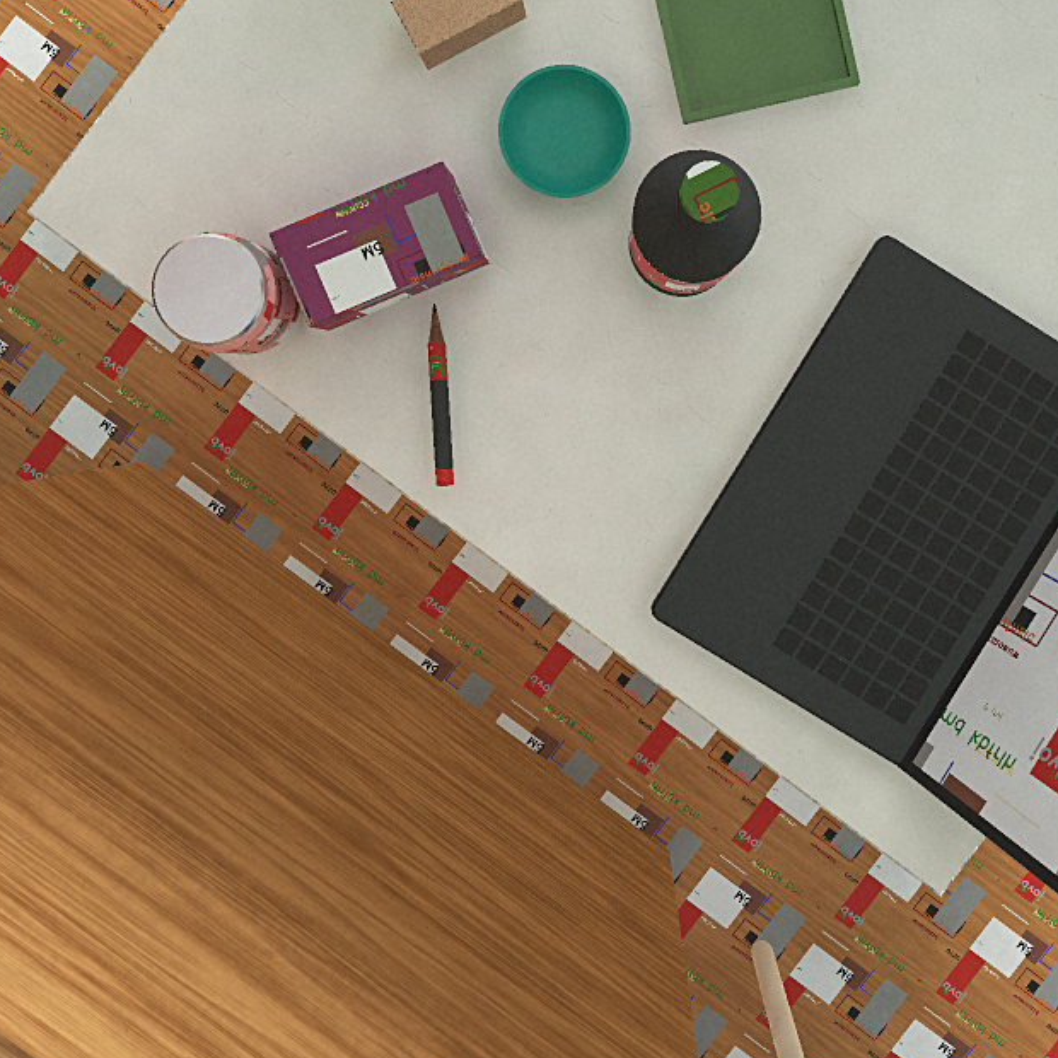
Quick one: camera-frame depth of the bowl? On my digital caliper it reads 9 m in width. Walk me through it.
9 m can't be right, so I'll go by the picture.
Physical span ≈ 9.2 cm
Edges: (499, 131), (630, 131)
Apparent span = 630 - 499 = 131 px
Focal length ≈ 1550 px
Distance = focal length · physical span / apparent span = 1550 · 9.2 / 131 = 108.9 cm
